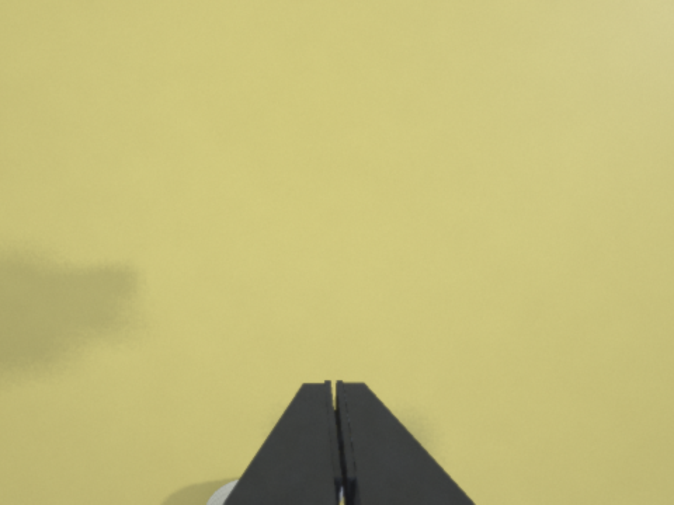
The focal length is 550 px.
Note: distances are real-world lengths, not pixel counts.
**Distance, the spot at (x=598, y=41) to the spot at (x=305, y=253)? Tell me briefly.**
~108 millimeters

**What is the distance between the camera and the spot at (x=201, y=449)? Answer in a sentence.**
It's about 216 millimeters away.

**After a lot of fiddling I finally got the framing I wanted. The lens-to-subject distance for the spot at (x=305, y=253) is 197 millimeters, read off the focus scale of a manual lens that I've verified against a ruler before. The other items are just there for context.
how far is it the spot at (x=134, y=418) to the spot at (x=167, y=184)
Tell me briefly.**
104 millimeters

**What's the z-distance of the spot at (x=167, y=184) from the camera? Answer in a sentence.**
It's 182 millimeters away.

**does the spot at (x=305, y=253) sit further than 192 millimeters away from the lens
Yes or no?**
yes

